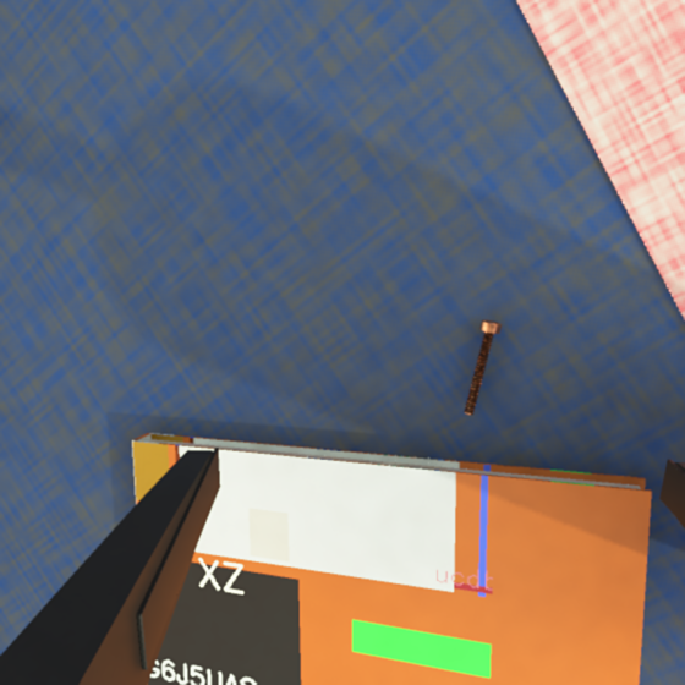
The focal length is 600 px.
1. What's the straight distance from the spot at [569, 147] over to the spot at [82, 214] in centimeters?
15.8 cm
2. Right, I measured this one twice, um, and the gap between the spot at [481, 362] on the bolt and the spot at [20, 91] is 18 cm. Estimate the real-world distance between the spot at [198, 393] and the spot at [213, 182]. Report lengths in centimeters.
6.9 cm
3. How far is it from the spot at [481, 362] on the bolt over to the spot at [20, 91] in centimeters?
18 cm
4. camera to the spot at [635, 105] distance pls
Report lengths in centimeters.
15 cm
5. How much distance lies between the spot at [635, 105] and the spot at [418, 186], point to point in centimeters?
5.7 cm
